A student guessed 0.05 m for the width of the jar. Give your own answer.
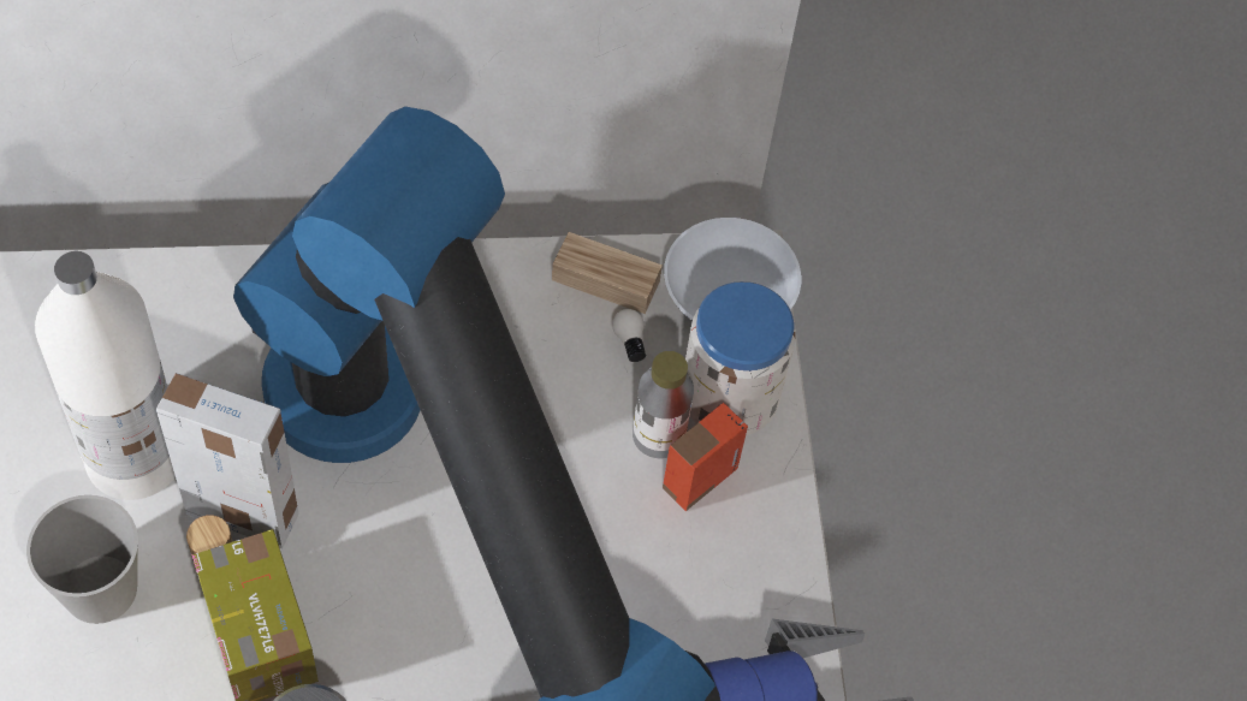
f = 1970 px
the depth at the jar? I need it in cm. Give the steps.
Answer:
Real size: about 8.6 cm
Edge pixels: (688, 343), (787, 368)
Apparent size = sqrt((787 - 688)^2 + (368 - 343)^2) = 102 px
Distance from the camera = focal length * real size / apparent size = 1970 * 8.6 / 102 = 166.1 cm
